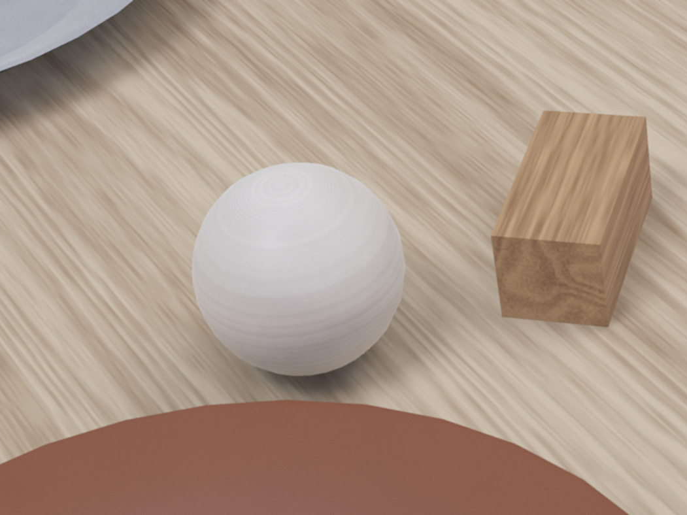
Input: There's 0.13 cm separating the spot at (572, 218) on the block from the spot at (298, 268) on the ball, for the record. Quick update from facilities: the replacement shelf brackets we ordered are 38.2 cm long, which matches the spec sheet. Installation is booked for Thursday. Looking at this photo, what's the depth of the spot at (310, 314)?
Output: 53.4 cm.
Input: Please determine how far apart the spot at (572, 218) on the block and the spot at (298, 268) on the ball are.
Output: I think there's been a mix-up: it looks like 7.7 cm, not 0.13 cm.
